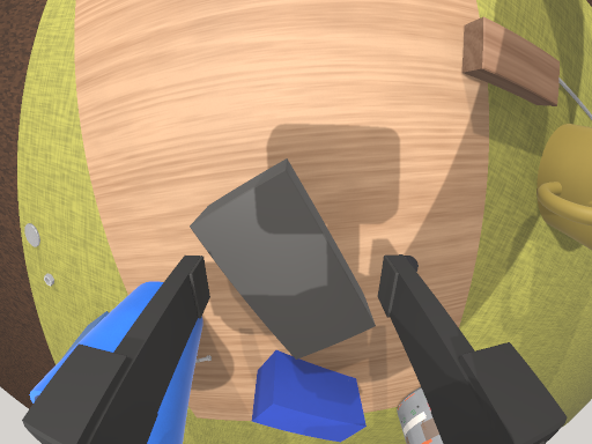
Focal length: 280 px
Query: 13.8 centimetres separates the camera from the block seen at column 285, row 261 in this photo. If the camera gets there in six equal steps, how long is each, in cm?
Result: 2.3 centimetres
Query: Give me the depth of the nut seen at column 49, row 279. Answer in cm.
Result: around 18.1 centimetres
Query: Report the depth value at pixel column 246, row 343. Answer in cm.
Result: around 20.6 centimetres
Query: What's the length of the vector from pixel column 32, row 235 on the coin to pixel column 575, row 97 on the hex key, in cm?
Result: around 48.4 centimetres
